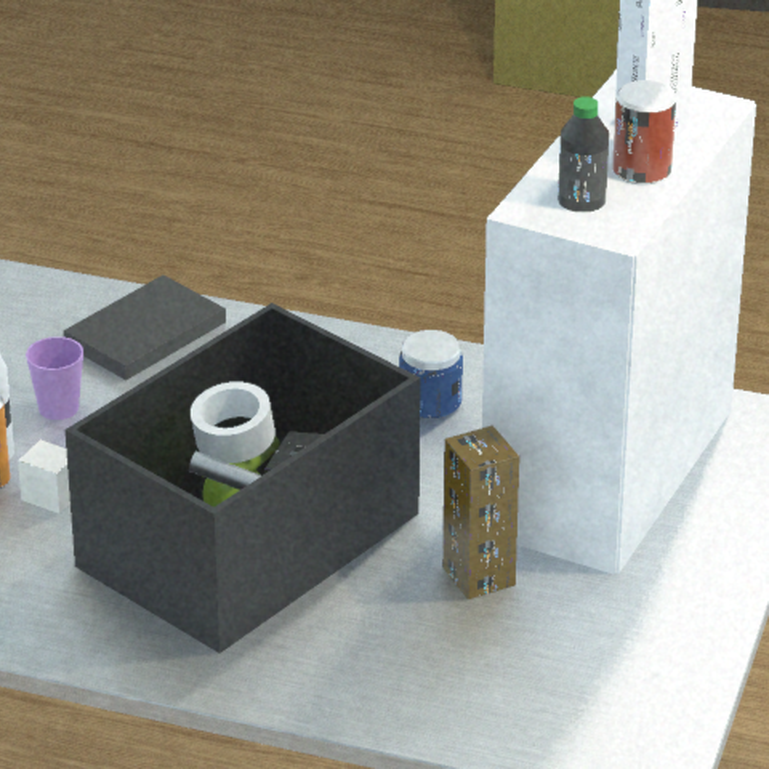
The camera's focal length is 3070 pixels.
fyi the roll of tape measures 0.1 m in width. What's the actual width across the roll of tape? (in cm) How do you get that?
Real size: about 10.0 cm, as given
Answer: 10.0 cm
